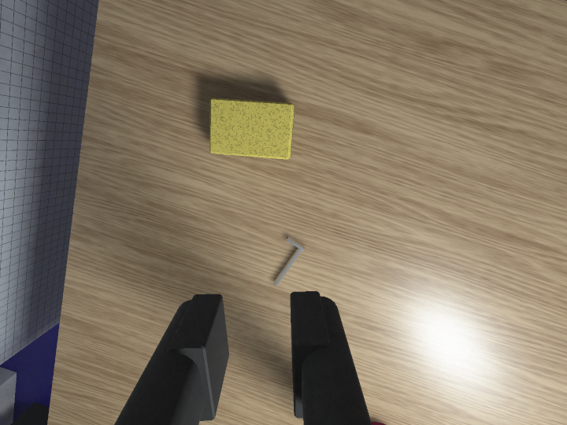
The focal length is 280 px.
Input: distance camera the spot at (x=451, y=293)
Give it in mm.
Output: The spot at (x=451, y=293) is at a depth of 392 mm.
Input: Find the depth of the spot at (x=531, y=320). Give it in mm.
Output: The camera sees the spot at (x=531, y=320) at a depth of 392 mm.
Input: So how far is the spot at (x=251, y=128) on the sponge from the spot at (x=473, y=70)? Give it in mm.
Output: Straight-line distance, the spot at (x=251, y=128) on the sponge to the spot at (x=473, y=70): 267 mm.
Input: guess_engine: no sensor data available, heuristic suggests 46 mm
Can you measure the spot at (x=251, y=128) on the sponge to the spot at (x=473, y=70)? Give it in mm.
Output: A string stretched from the spot at (x=251, y=128) on the sponge to the spot at (x=473, y=70) would measure 267 mm.
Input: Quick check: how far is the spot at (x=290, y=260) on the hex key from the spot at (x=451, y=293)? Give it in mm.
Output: Measured point to point, the spot at (x=290, y=260) on the hex key and the spot at (x=451, y=293) are 230 mm apart.
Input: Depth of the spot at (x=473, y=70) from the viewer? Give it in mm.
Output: The z-distance from the camera to the spot at (x=473, y=70) is 325 mm.
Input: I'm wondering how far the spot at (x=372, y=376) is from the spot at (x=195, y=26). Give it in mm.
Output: The spot at (x=195, y=26) and the spot at (x=372, y=376) are 549 mm apart.
